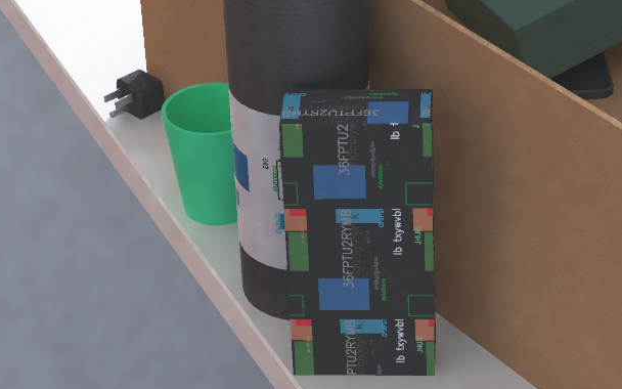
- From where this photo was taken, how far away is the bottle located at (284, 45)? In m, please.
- approx. 1.41 m
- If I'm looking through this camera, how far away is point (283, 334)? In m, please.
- approx. 1.51 m
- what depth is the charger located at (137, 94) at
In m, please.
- approx. 1.73 m
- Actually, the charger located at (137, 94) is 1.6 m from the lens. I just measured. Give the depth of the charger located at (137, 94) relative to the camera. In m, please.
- 1.6 m
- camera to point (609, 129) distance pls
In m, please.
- approx. 1.2 m
